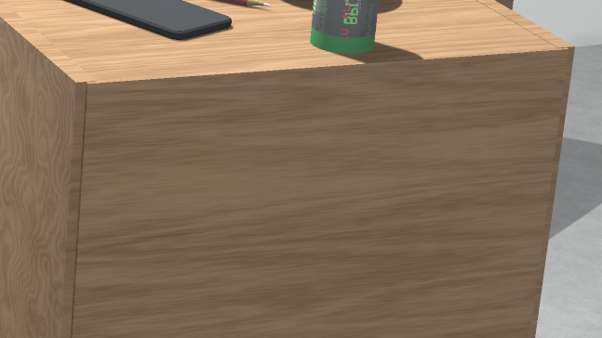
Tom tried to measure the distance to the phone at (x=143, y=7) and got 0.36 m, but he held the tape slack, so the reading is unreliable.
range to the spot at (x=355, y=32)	2.08 m.
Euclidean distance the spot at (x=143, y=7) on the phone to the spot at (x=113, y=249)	0.24 m.
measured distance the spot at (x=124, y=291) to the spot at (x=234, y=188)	0.13 m.
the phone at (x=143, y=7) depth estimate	2.13 m.
